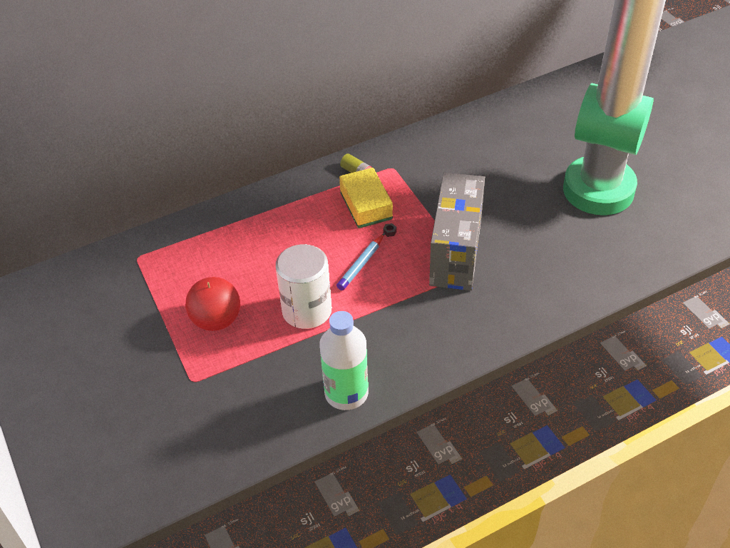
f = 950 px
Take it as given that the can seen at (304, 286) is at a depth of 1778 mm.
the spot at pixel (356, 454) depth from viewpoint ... 3130 mm
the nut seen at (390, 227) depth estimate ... 2052 mm
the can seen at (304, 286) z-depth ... 1778 mm
